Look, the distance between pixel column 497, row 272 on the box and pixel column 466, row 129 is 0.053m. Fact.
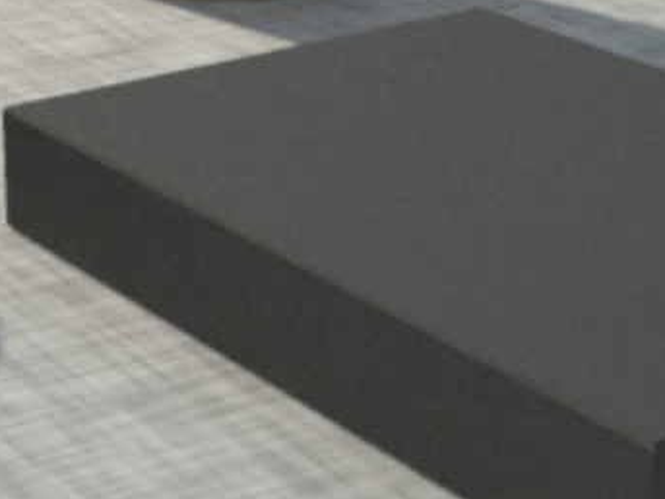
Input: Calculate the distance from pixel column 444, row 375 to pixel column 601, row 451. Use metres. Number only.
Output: 0.025
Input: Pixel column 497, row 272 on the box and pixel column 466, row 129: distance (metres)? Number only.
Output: 0.053
